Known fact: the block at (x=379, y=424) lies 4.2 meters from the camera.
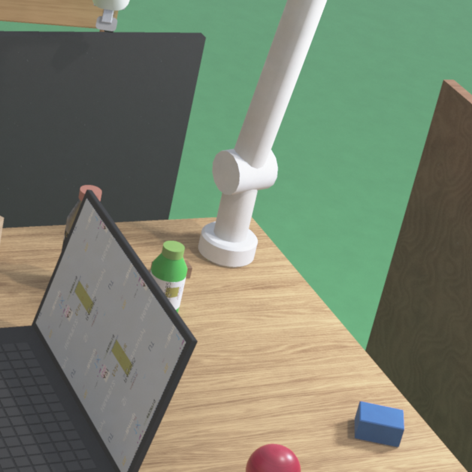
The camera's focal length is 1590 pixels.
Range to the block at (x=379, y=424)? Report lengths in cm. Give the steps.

Depth = 420.0 cm (given)
No estimate is needed, so the answer is 420.0 cm.
